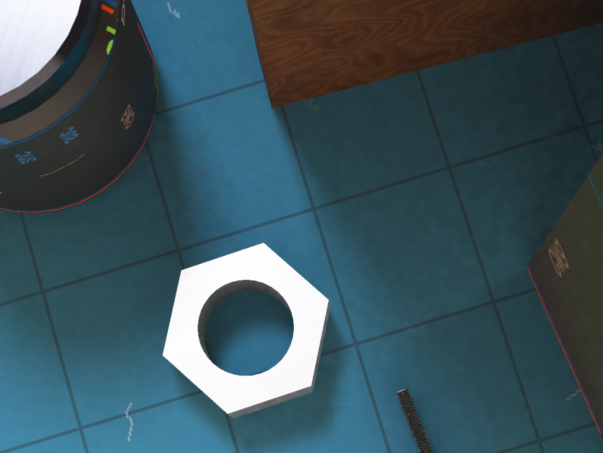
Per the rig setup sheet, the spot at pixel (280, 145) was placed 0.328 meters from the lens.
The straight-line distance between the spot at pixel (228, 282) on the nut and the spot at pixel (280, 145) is 0.034 meters.
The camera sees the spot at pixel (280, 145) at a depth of 0.328 meters.
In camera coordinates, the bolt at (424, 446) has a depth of 0.312 meters.
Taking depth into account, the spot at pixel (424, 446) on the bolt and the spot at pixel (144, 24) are 0.101 meters apart.
